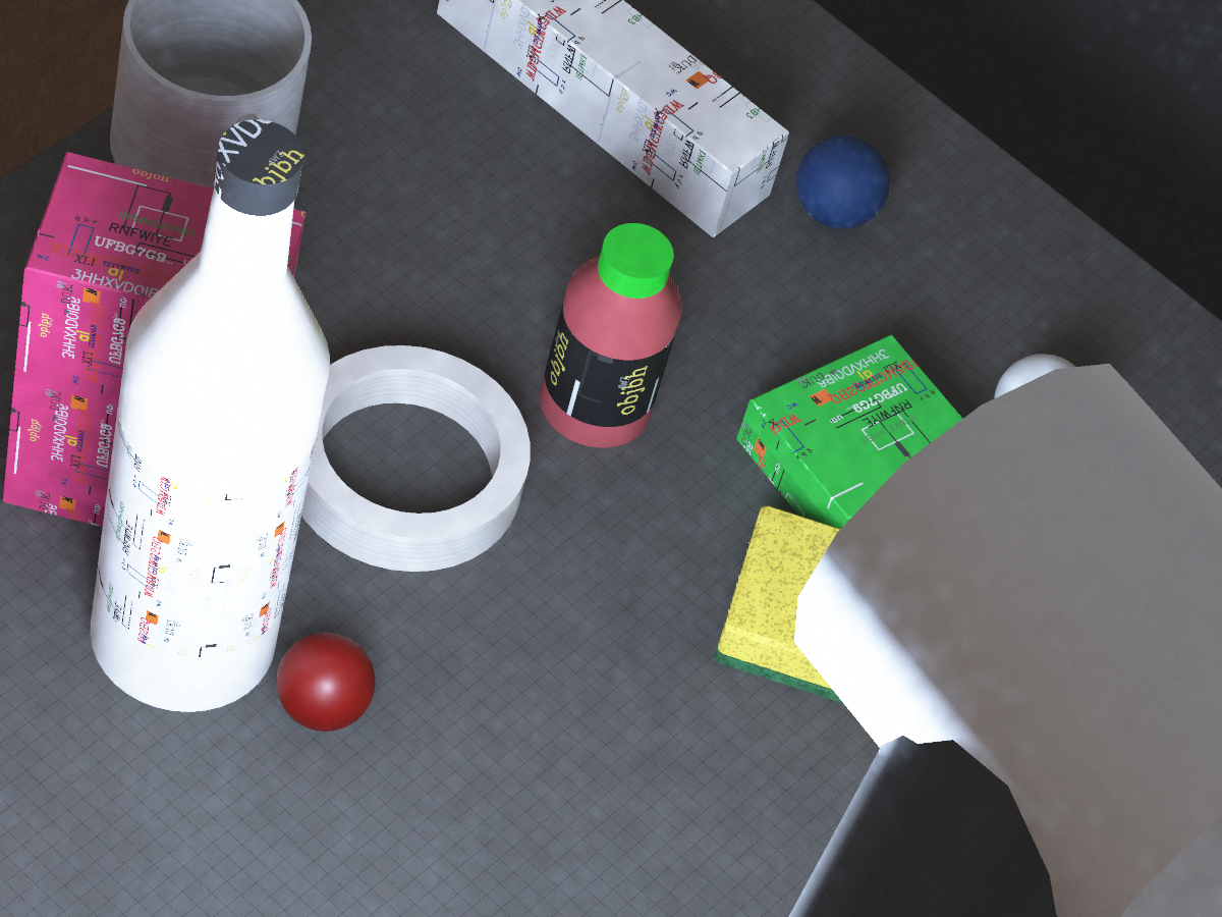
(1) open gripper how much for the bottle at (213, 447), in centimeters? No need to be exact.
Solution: Something like 8 cm.
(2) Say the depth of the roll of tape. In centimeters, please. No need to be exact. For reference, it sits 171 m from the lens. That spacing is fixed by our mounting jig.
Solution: 171 m can't be right. It looks like about 171 cm.
